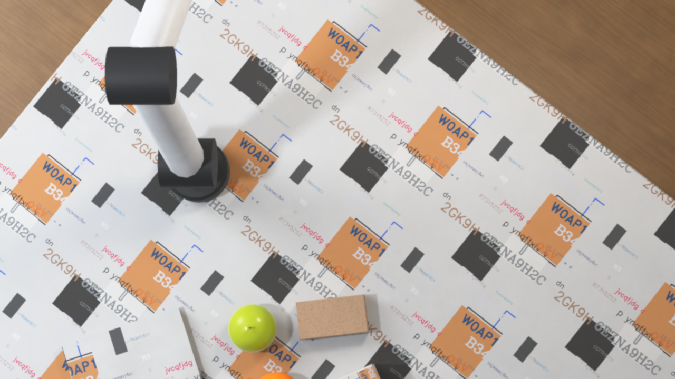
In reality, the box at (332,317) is 0.05 m wide.
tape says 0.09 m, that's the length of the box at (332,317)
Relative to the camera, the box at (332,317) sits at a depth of 2.35 m.
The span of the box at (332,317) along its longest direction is 0.09 m.
